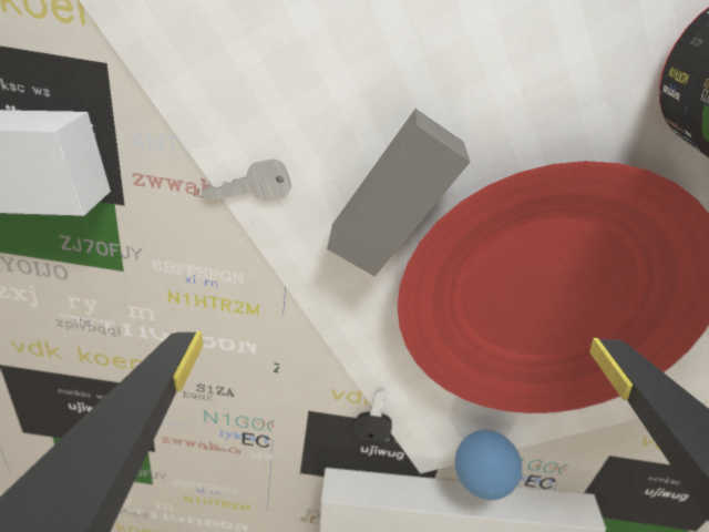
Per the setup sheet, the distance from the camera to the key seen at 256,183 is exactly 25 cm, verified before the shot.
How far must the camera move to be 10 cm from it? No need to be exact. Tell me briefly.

That comes to 15 cm.

